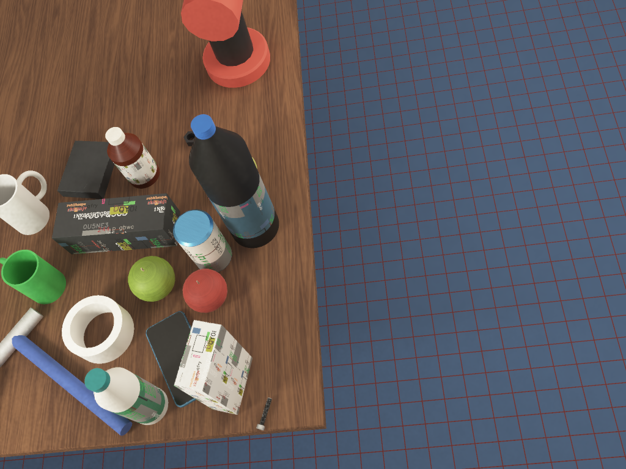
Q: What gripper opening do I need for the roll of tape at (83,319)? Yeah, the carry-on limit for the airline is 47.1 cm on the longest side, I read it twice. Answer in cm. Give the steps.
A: Depth ≈ 103.6 cm
Opposite edges: (70, 309), (125, 350)
Size in pixels = √((125 - 70)² + (350 - 309)²) = 69 px
Focal length ≈ 620 px
True size = depth · size in pixels / focal length = 103.6 · 69 / 620 = 11.5 cm
